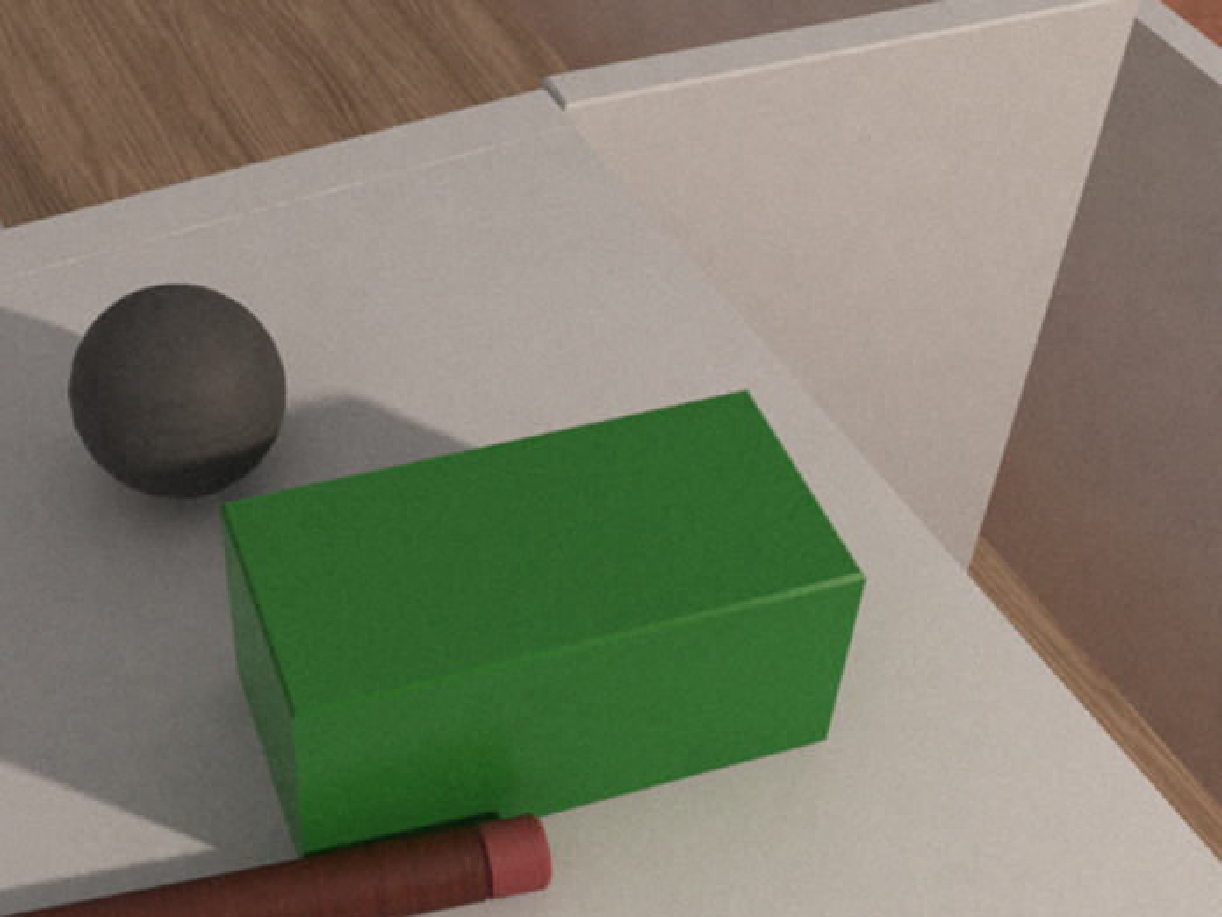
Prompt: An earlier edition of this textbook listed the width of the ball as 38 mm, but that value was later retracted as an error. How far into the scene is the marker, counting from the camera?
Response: The camera is separated from the marker by 296 mm.

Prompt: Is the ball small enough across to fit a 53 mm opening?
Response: Yes

